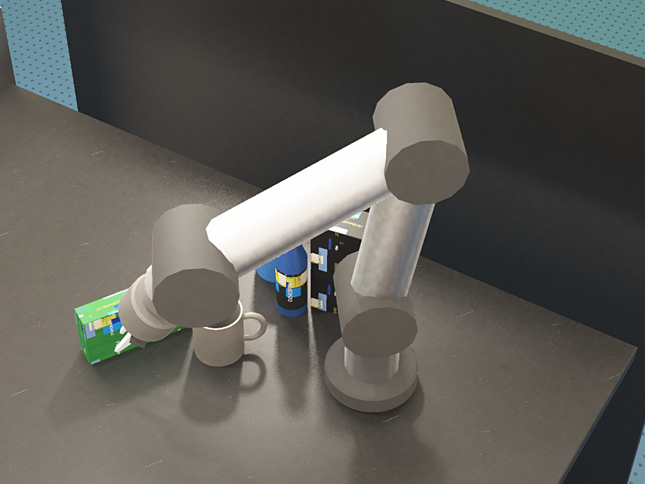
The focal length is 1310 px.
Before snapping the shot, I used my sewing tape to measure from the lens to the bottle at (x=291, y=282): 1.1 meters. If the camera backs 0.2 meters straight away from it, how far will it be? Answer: It works out to 1.3 meters.
